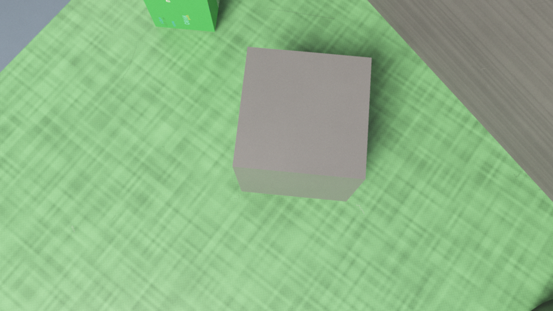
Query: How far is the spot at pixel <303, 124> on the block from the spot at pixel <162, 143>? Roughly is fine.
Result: 4 inches.
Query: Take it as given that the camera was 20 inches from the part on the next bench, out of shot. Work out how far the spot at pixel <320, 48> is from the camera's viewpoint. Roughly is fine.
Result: 11 inches.
